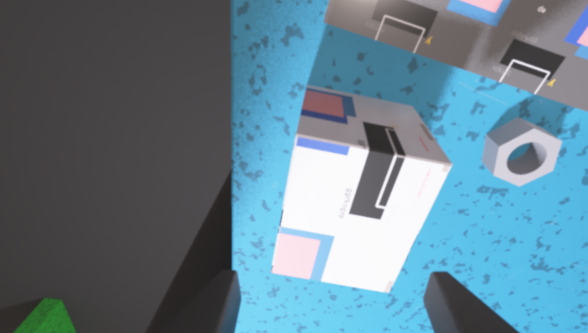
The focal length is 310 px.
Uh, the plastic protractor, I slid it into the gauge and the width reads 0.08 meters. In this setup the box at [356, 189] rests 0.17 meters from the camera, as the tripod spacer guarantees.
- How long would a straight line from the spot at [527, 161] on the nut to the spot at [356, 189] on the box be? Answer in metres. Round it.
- 0.17 meters.
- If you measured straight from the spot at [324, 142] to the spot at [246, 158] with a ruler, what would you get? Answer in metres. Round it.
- 0.13 meters.
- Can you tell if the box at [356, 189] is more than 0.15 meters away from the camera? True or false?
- True.
